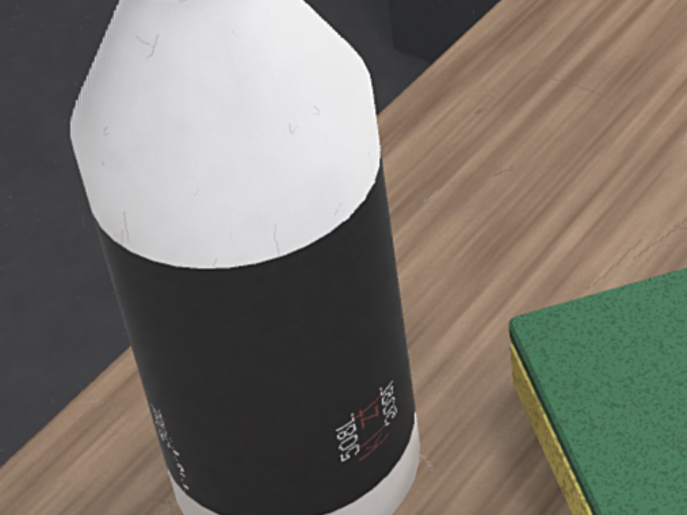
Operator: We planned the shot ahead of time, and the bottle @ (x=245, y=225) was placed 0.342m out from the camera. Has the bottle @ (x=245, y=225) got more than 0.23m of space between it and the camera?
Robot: yes
